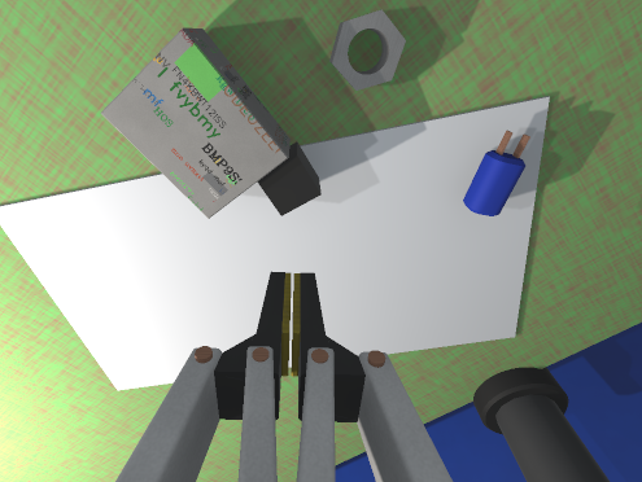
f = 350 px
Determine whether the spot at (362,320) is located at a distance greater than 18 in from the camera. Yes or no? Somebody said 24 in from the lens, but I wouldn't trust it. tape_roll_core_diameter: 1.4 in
No.
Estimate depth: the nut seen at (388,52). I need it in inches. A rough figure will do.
Around 8 in.
